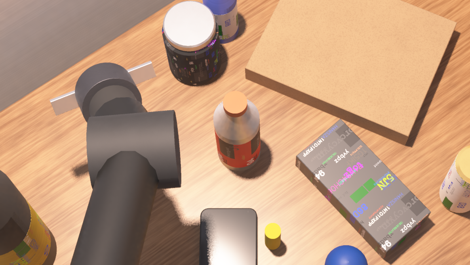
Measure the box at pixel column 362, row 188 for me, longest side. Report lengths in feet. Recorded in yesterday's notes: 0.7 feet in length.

0.7 feet

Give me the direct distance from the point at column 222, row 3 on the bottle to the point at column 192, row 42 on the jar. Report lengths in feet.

0.3 feet

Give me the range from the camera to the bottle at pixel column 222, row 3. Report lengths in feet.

5.2 feet

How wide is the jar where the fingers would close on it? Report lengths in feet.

0.3 feet

